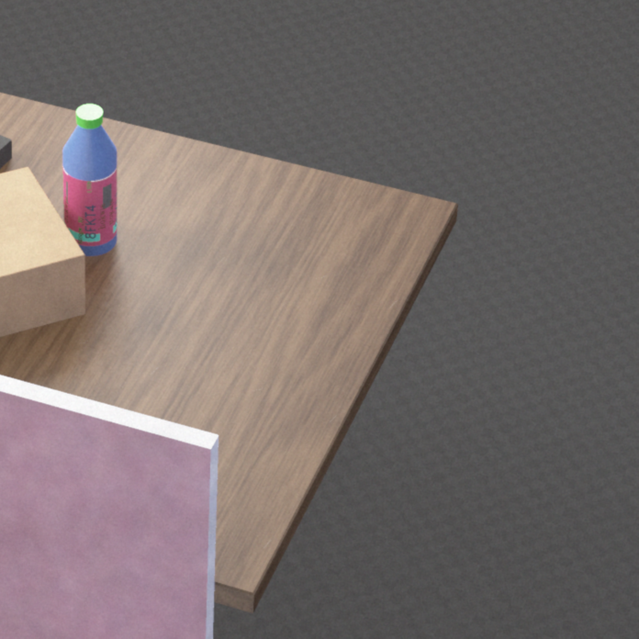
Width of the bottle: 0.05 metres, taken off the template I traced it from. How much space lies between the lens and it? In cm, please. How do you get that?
Physical size = 5.0 cm (from the question)
Endpoints: (63, 179), (116, 179)
Size in pixels = 116 - 63 = 53 px
Focal length: about 3010 px
Depth = focal length * physical size / size in pixels = 3010 * 5.0 / 53 = 284.0 cm
